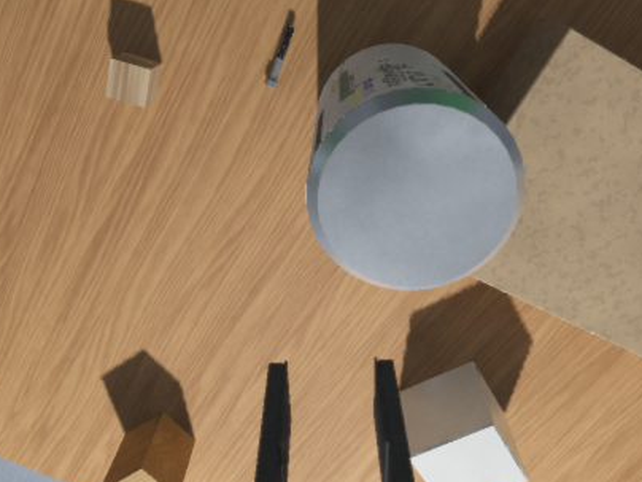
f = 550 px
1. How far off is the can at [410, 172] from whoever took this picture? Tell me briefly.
Depth: 17.5 centimeters.
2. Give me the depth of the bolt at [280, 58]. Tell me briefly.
The camera is 26.1 centimeters from the bolt at [280, 58].
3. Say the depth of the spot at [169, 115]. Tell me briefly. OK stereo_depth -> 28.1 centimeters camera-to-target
You said it's 28.1 centimeters.
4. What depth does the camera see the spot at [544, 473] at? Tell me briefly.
39.4 centimeters.
